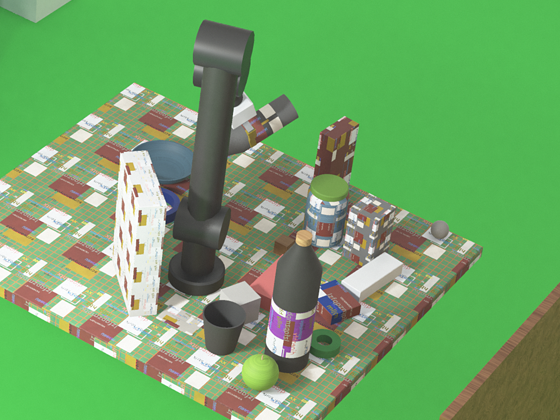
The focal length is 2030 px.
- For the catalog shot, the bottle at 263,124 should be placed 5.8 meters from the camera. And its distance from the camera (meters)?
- 4.28 meters
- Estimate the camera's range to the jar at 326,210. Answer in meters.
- 4.21 meters
